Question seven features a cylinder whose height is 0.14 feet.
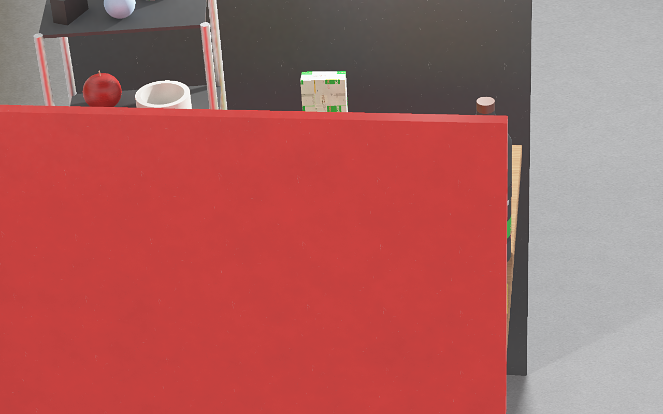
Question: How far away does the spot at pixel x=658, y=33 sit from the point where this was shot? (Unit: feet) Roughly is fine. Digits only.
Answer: 17

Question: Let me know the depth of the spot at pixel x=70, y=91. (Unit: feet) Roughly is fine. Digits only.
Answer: 10

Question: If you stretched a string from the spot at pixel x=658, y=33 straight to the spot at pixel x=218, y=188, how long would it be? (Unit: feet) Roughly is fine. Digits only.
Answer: 10

